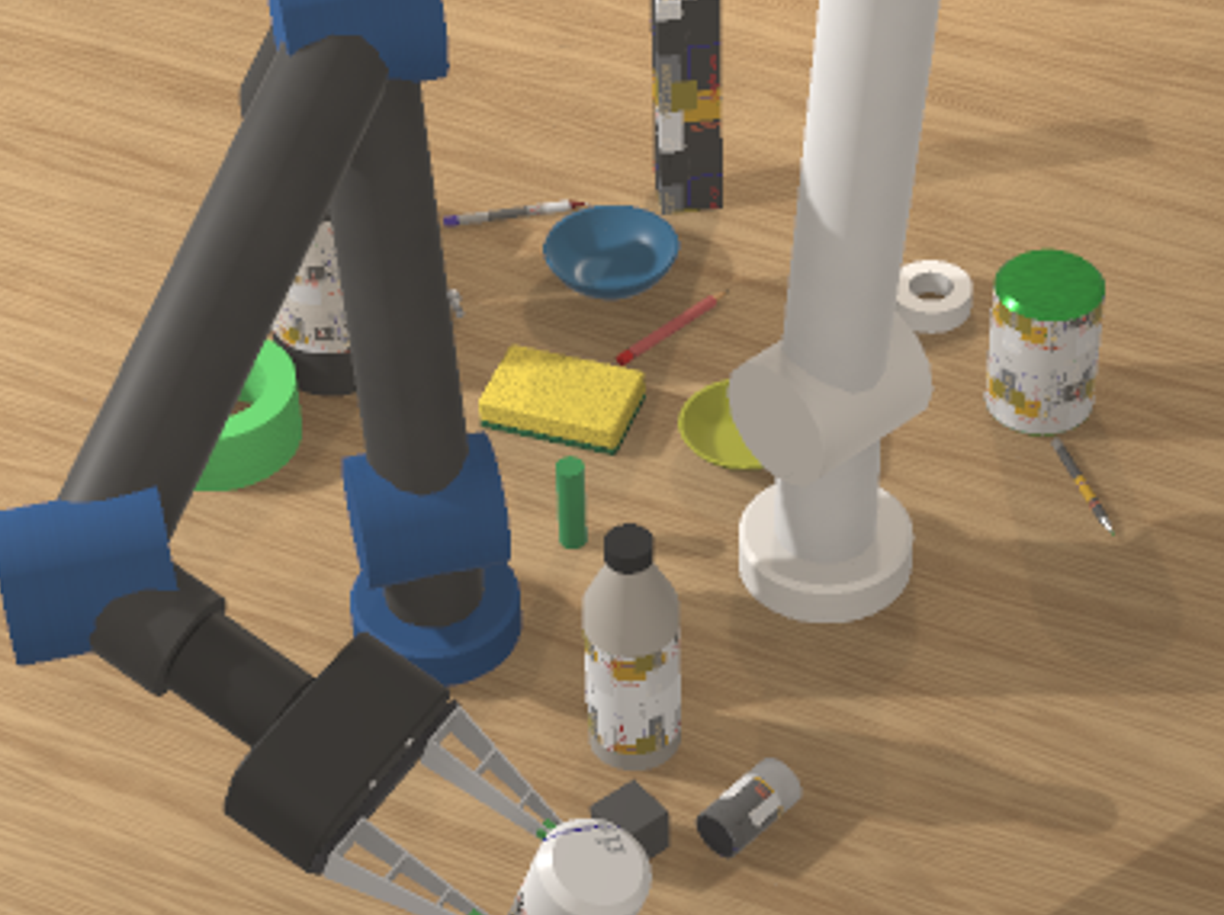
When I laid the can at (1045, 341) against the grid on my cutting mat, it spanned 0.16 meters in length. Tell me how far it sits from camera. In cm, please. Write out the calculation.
True span = 16.0 cm (as stated)
Edge pixels: (1037, 435), (1052, 253)
Span in pixels = sqrt((1052 - 1037)^2 + (435 - 253)^2) = 183 px
Focal length ≈ 3110 px
Distance = focal length * true span / span in pixels = 3110 * 16.0 / 183 = 271.9 cm
